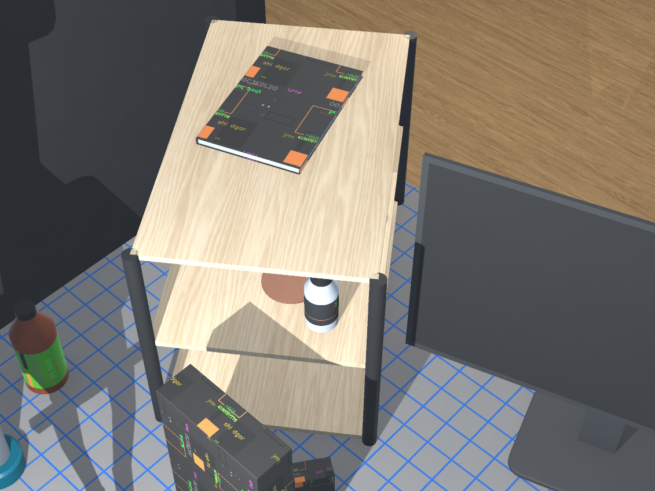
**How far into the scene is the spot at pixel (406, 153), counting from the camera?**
Around 179 cm

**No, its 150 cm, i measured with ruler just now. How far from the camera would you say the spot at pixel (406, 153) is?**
150 cm

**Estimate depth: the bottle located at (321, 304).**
Around 117 cm

